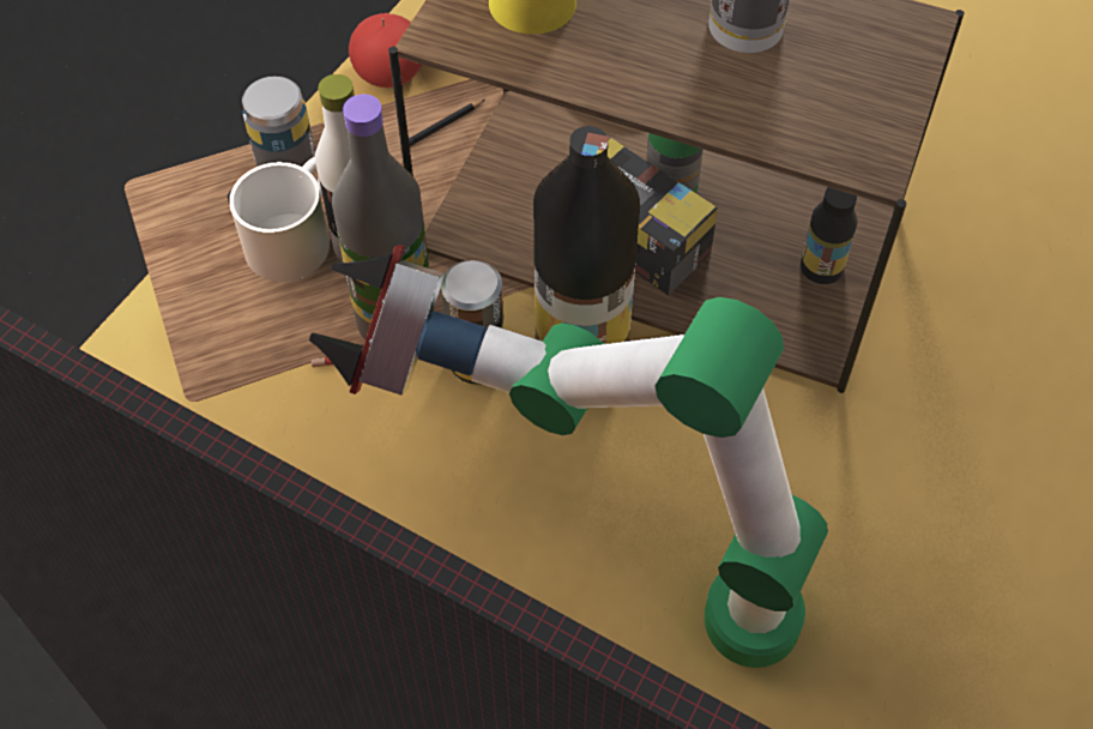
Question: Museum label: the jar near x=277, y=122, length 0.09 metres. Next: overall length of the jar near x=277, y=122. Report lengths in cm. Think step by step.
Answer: Actual size = 9.0 cm (from the question)
There's nothing to calculate: the length is 9.0 cm.
